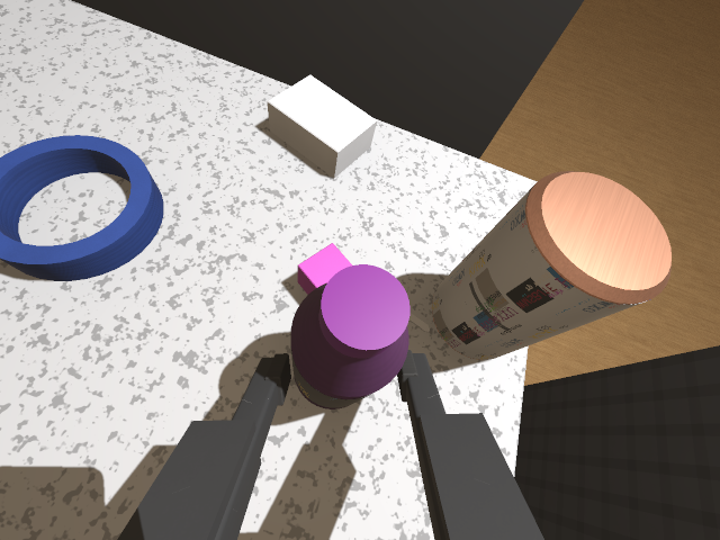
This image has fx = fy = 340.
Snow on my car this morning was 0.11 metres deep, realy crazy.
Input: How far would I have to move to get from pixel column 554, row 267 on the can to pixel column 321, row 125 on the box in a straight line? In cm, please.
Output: 20.5 cm
